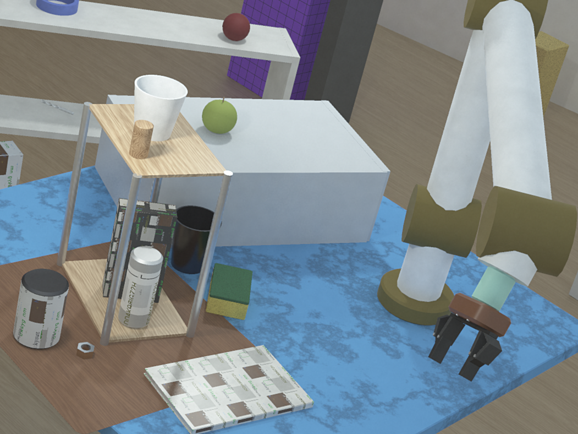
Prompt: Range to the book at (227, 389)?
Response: 2.12m.

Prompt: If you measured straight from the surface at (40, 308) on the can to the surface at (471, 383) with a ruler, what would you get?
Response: 0.76m.

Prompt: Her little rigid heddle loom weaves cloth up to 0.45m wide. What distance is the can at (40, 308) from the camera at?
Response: 2.07m.

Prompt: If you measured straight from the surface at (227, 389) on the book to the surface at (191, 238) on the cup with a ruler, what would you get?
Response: 0.34m.

